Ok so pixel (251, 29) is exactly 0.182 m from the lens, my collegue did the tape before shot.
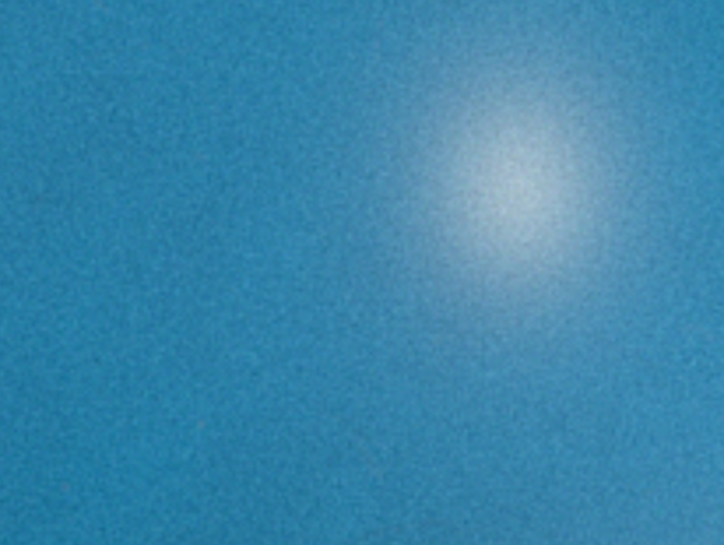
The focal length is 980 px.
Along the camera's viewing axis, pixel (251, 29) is 0.182 m out.
